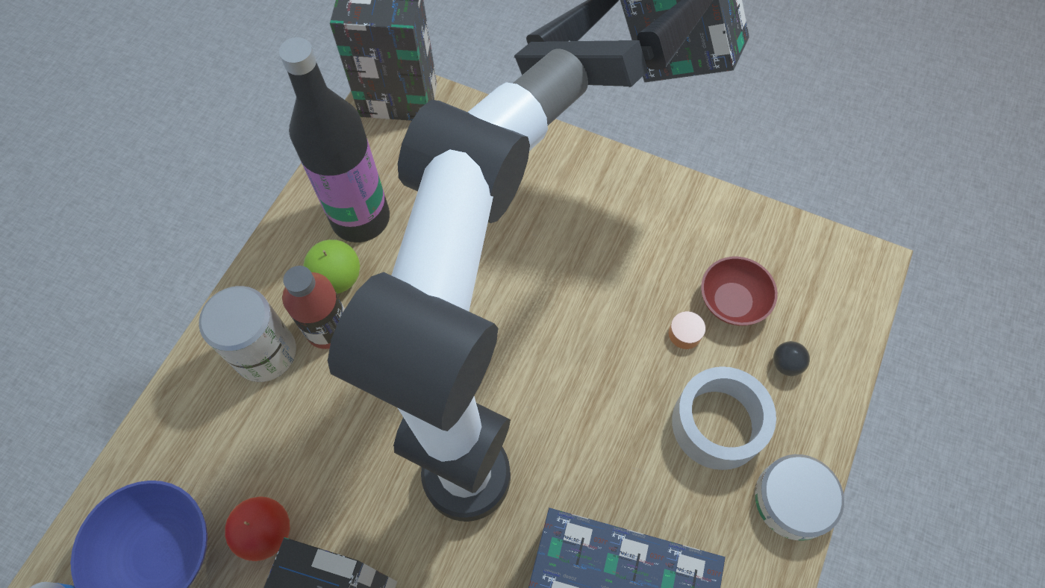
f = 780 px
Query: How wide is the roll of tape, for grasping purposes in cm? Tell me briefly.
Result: roughly 11.2 cm
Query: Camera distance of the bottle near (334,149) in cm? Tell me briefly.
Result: Approximately 80.3 cm.
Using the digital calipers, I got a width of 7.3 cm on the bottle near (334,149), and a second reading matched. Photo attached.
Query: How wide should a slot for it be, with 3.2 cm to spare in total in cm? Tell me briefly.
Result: Going by the figure you gave, it's 10.5 cm.
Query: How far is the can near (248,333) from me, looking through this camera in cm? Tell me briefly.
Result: That's 80.2 cm.
